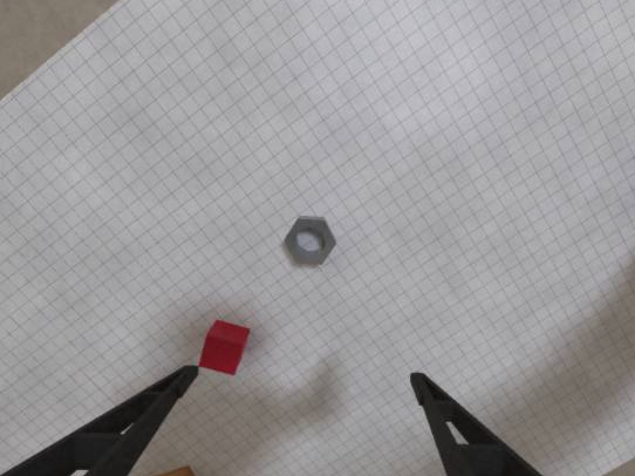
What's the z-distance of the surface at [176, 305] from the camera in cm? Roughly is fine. 29 centimeters.
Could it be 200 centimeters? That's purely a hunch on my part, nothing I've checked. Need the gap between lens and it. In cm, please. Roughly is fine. 29 centimeters.
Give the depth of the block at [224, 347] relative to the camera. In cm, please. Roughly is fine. 27 centimeters.
